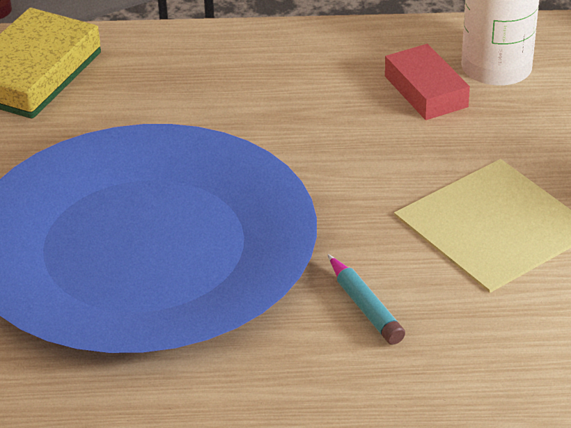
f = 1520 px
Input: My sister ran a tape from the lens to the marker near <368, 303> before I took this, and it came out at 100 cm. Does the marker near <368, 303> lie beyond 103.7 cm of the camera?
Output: No
